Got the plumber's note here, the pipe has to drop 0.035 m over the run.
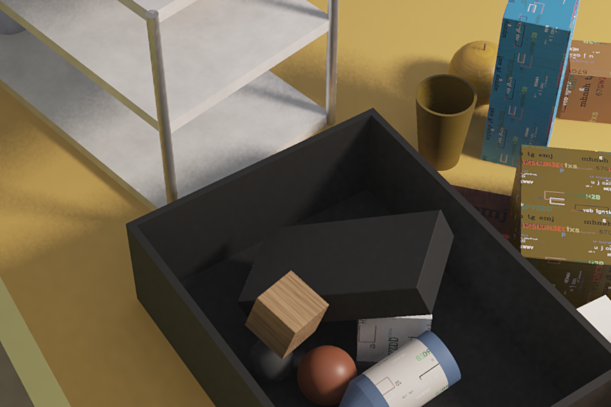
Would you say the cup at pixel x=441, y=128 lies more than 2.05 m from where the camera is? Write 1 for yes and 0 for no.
0
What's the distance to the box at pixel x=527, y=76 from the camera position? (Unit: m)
About 1.36 m
